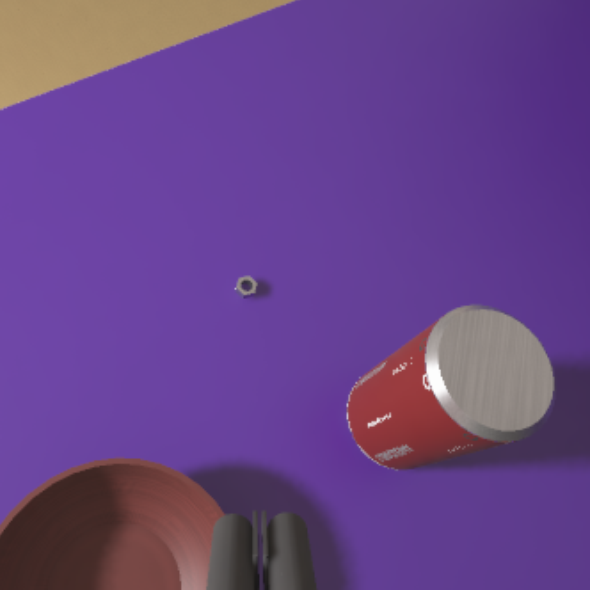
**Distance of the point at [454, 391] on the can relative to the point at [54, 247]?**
Approx. 0.264 m.

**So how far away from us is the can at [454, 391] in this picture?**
Approx. 0.267 m.

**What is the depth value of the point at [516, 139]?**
Approx. 0.513 m.

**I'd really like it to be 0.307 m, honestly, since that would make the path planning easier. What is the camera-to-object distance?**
Approx. 0.513 m.

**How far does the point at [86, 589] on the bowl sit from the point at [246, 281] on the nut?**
Approx. 0.202 m.

